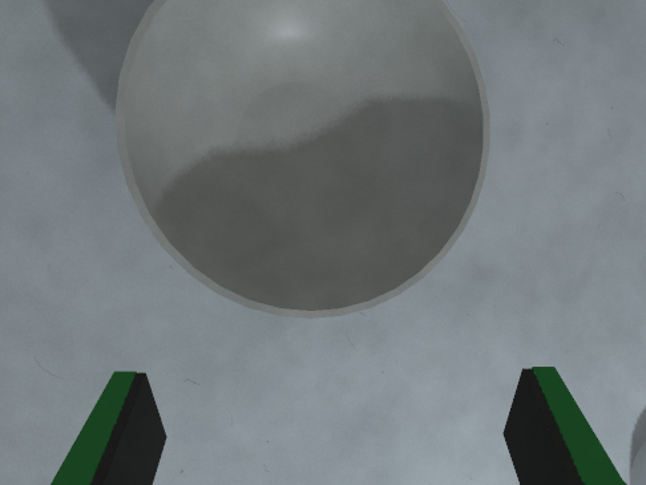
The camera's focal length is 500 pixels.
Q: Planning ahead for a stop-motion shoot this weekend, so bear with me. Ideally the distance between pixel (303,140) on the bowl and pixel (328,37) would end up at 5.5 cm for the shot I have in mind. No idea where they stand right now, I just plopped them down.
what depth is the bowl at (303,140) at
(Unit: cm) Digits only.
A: 23.1
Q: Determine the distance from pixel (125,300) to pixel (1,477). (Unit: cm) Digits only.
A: 9.2
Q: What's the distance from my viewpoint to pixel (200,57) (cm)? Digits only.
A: 20.5
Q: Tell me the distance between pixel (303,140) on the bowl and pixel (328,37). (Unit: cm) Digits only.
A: 4.6
